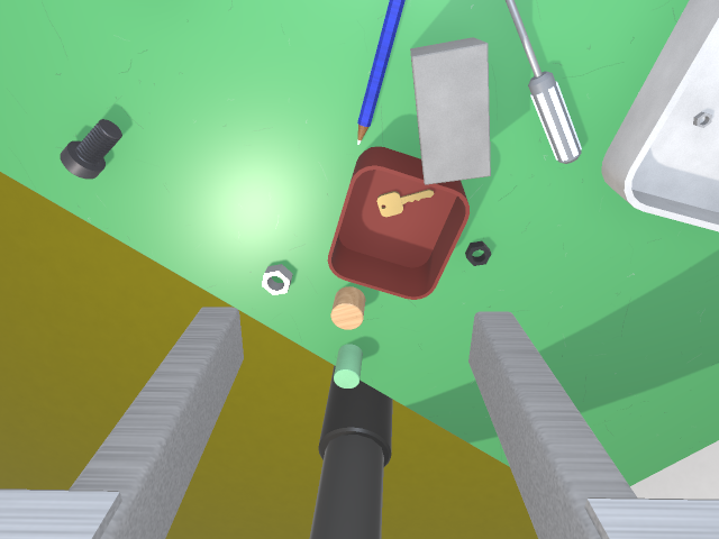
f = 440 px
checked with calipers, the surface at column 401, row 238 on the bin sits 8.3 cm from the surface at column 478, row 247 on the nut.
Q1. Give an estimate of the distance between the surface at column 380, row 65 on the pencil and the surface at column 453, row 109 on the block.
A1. About 9.3 cm

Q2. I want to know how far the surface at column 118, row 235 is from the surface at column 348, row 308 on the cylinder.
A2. About 28.7 cm

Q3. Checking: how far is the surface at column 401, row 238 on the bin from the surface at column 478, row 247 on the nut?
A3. 8.3 cm

